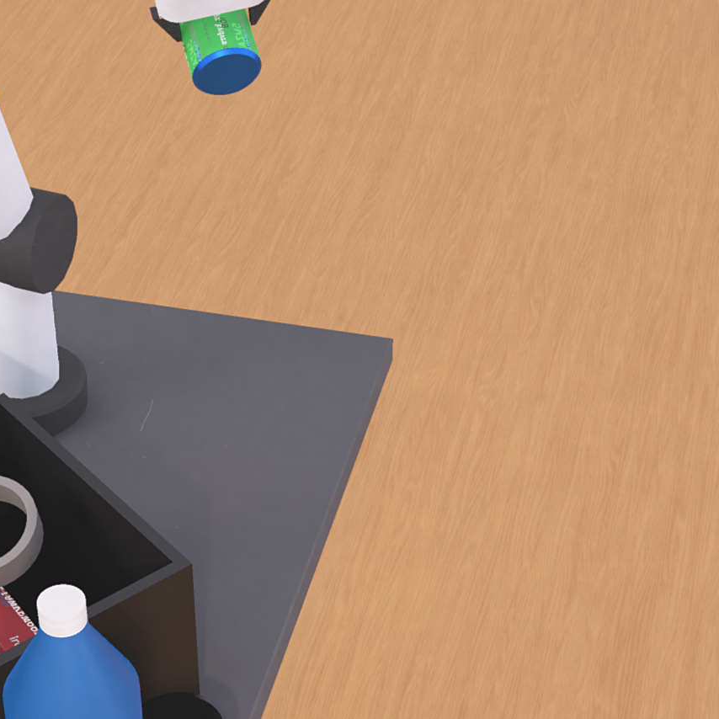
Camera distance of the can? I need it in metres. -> 2.1
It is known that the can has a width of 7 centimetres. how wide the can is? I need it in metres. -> 0.07
